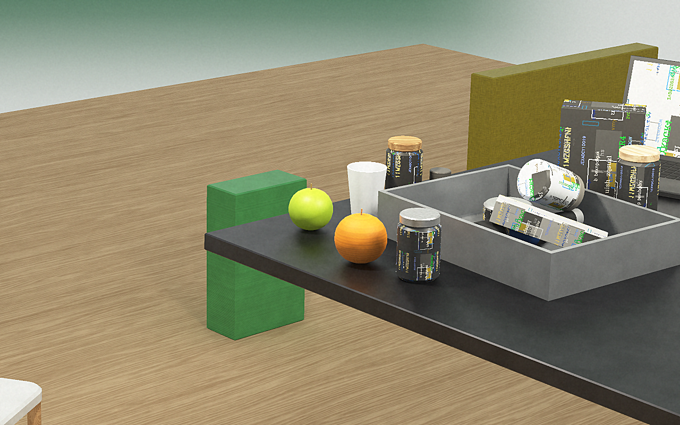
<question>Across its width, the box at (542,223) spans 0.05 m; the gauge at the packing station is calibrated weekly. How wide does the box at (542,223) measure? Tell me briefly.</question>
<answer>0.05 m</answer>
